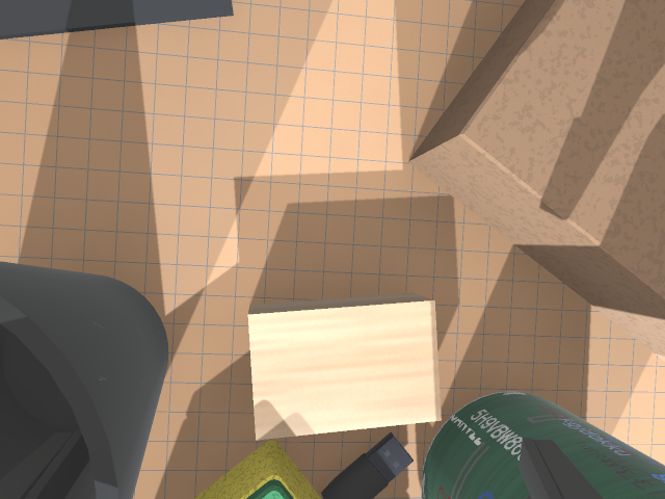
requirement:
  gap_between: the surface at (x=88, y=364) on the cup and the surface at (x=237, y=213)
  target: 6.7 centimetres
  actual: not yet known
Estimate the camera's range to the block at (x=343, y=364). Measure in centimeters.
approximately 16.8 centimetres
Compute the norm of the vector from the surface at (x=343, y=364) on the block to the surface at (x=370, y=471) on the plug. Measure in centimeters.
approximately 4.6 centimetres
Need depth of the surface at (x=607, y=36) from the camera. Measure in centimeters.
approximately 14.9 centimetres
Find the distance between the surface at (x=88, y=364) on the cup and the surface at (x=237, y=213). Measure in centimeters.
approximately 10.9 centimetres
